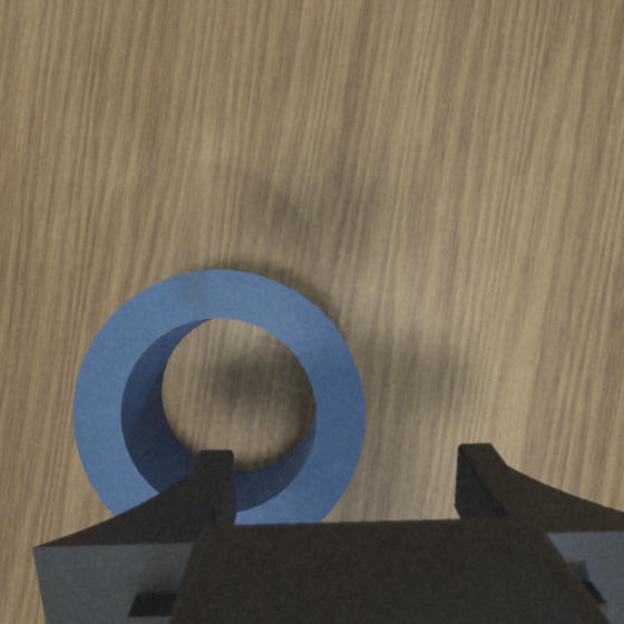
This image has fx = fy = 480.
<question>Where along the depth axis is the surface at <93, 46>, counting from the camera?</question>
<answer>The camera sees the surface at <93, 46> at a depth of 9.1 inches.</answer>
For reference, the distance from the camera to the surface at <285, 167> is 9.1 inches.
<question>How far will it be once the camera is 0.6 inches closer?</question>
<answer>That comes to 8.5 inches.</answer>
